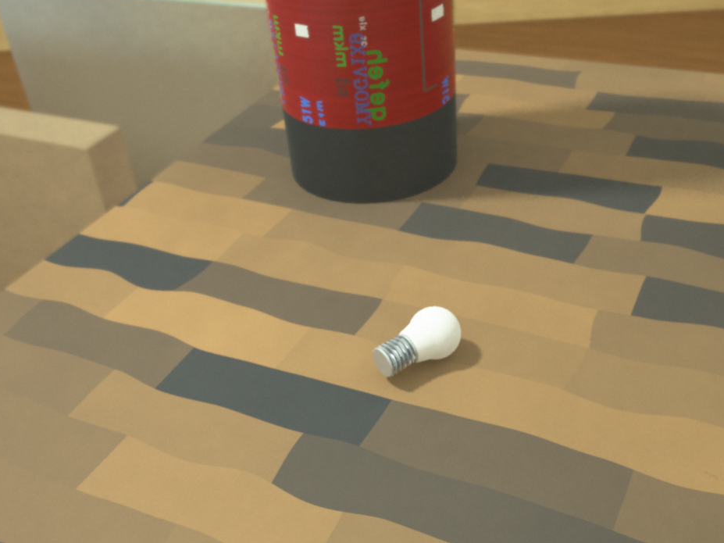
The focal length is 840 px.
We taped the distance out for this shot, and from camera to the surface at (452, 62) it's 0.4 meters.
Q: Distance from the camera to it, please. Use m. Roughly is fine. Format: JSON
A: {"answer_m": 0.4}
